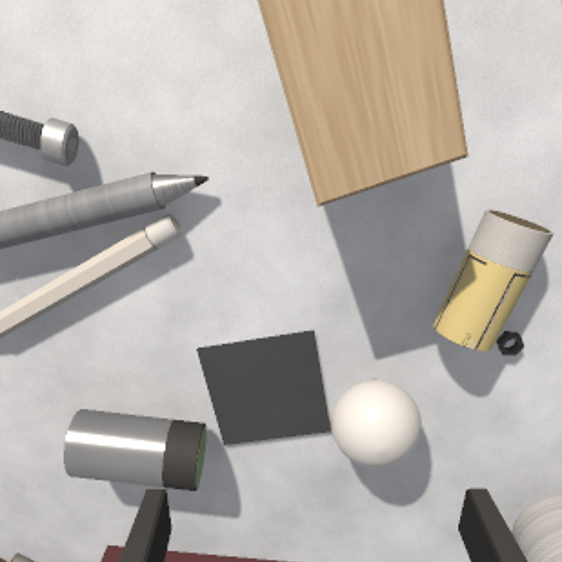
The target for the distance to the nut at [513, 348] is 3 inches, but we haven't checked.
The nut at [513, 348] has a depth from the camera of 9 inches.
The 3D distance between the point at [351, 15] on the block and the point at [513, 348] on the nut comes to 6 inches.
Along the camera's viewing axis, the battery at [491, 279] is 8 inches out.
